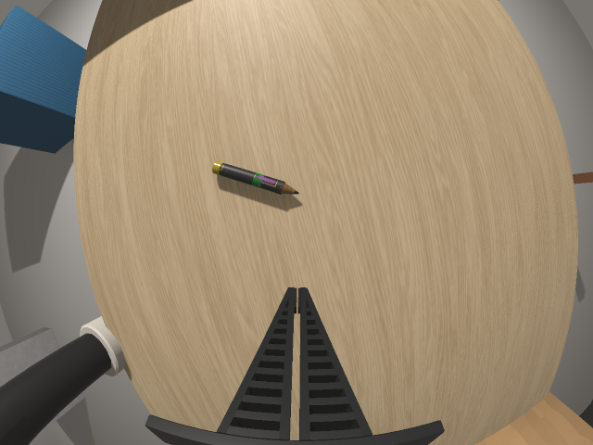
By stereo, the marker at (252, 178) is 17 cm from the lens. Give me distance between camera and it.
17 cm
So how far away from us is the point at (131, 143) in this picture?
~18.6 cm
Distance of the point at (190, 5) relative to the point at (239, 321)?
~34.2 cm
